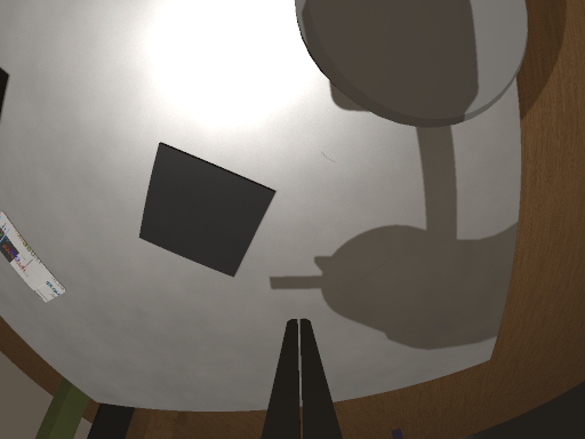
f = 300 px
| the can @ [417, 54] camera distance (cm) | 8 |
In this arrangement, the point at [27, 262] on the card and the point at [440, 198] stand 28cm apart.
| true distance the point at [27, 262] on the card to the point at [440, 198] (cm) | 28 |
